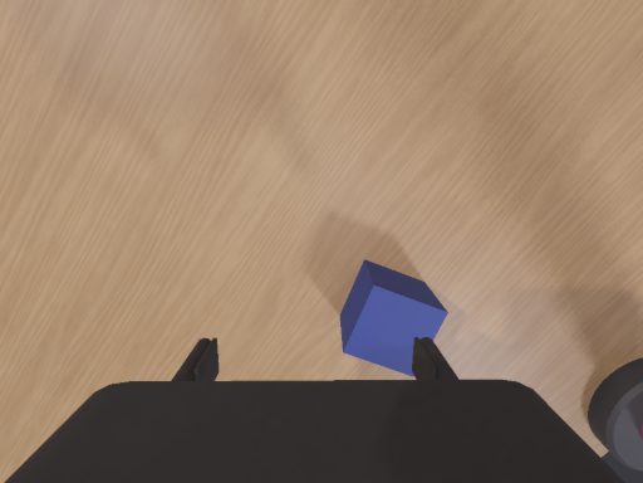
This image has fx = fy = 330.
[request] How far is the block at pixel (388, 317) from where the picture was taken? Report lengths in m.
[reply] Around 0.187 m.
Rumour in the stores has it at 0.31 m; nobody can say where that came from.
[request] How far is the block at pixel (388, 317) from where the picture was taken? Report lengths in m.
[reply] Depth: 0.187 m.
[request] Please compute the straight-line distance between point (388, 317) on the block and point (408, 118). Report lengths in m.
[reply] Just about 0.12 m.
